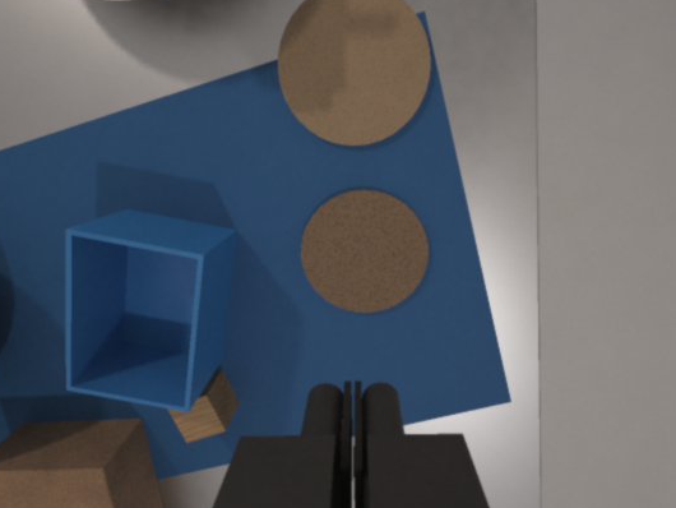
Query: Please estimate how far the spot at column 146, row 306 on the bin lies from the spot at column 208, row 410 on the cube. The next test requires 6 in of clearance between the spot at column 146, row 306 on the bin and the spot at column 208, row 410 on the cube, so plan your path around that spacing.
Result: roughly 3.4 in
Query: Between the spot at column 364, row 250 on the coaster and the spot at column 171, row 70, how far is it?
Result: roughly 6.6 in
